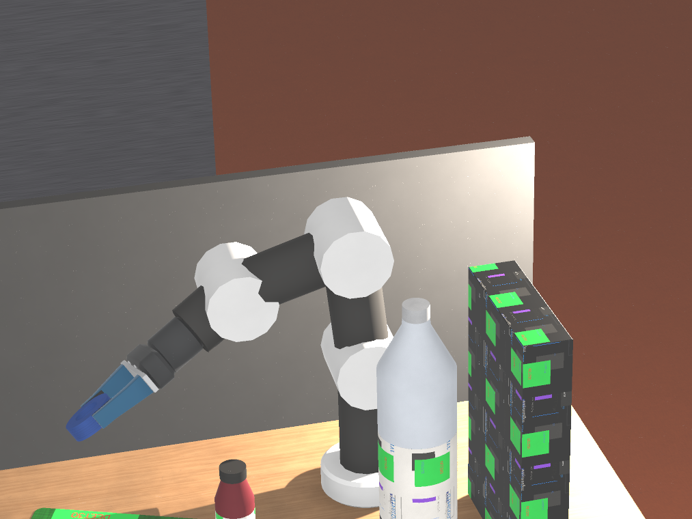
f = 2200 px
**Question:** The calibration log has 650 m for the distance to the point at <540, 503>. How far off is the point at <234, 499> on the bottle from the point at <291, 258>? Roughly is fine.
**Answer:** 0.3 m.

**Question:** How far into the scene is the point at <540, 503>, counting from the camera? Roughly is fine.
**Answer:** About 2.4 m, going by the photo. Is 650 m a typo?

